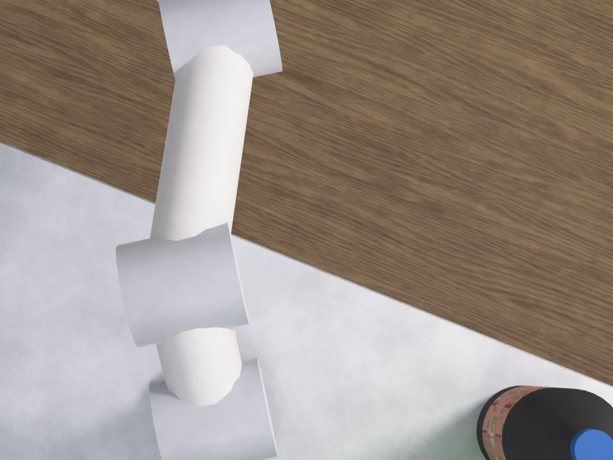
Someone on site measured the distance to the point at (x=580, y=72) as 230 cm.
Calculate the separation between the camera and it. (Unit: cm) The answer is 230 cm.
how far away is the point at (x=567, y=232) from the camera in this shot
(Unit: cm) The depth is 227.2 cm.
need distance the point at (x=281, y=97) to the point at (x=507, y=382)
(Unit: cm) 105.8 cm
